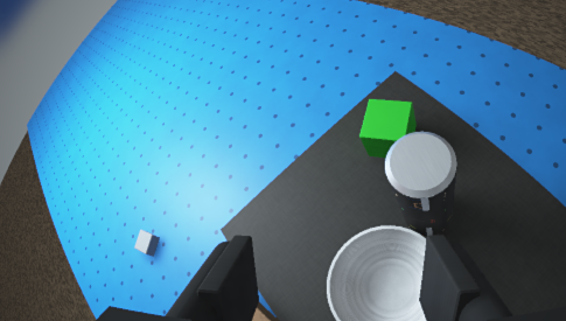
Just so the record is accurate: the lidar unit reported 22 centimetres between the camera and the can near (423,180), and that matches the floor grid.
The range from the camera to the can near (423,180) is 22 centimetres.
